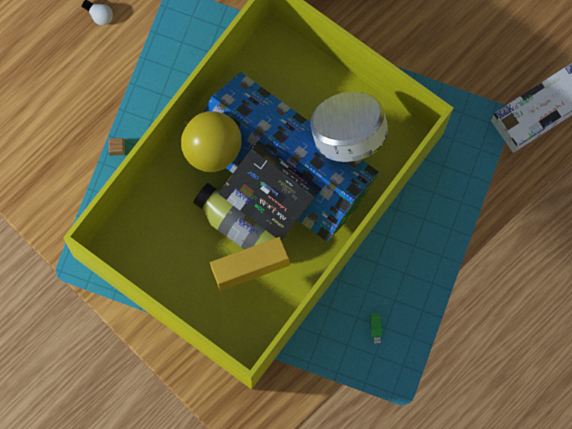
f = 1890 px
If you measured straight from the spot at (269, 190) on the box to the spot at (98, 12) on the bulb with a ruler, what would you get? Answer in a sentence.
They're about 0.3 m apart.
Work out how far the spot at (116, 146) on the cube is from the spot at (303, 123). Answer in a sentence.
My estimate is 0.2 m.
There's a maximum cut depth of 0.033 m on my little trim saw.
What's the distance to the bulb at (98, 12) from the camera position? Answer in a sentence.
The depth is 2.2 m.
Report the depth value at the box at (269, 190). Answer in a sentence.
I'd say 2.1 m.
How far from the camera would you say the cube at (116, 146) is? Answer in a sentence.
The camera is 2.2 m from the cube at (116, 146).
